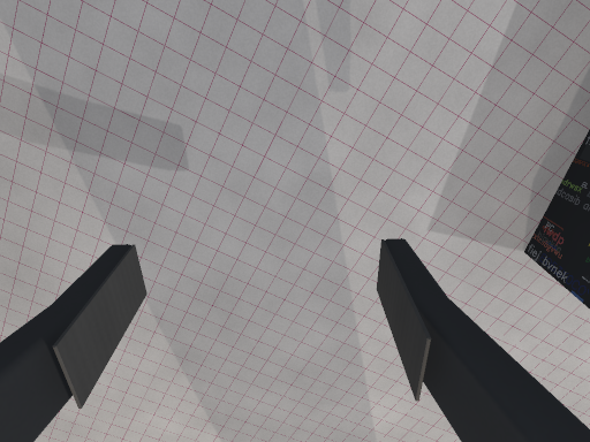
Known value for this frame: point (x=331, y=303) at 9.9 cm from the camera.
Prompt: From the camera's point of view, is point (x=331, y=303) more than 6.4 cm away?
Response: Yes

